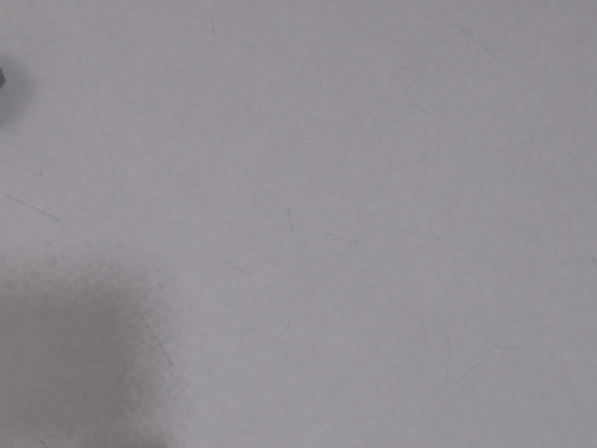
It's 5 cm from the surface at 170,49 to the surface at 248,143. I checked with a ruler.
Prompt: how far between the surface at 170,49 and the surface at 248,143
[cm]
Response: 5

